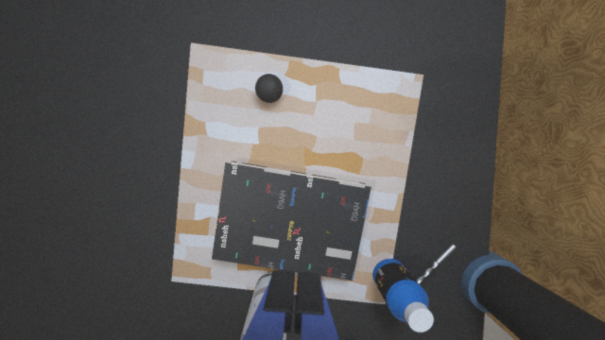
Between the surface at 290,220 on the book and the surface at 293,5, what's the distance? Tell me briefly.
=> approx 312 millimeters
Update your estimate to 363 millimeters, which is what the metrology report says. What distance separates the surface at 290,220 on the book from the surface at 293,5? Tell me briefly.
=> 363 millimeters
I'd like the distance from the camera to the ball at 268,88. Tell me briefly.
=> It's 418 millimeters away.
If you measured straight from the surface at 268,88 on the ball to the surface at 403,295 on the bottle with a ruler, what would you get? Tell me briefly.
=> Straight line: 375 millimeters.
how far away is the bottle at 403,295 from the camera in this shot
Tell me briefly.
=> Depth: 399 millimeters.
